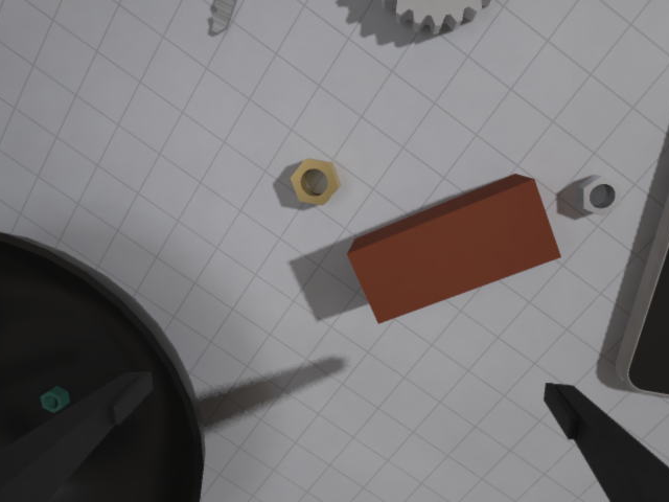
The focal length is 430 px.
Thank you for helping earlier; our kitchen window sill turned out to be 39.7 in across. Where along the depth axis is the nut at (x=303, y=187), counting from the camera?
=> 6.6 in.
